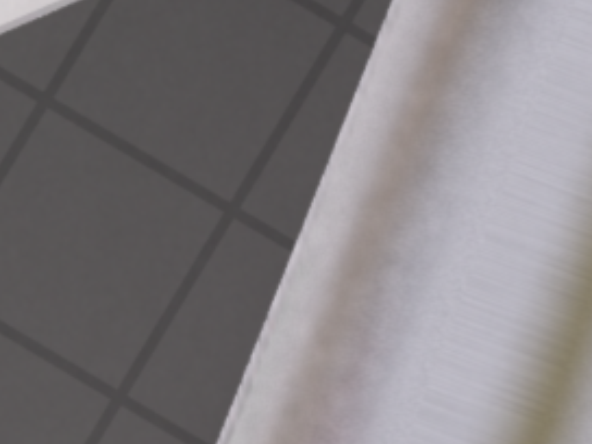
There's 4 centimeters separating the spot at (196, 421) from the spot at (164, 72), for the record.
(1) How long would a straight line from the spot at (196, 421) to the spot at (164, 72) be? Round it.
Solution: 4 centimeters
